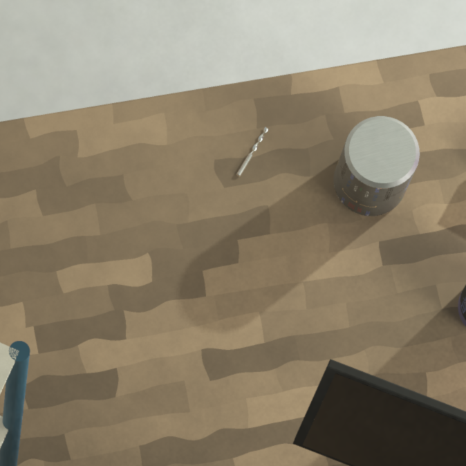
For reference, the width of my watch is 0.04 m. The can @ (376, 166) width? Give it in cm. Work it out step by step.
Depth ≈ 368.5 cm
Edges: (341, 153), (411, 179)
Apparent span = √((411 - 341)² + (179 - 153)²) = 75 px
Focal length ≈ 3760 px
Real span = depth × apparent span / focal length = 368.5 × 75 / 3760 = 7.4 cm
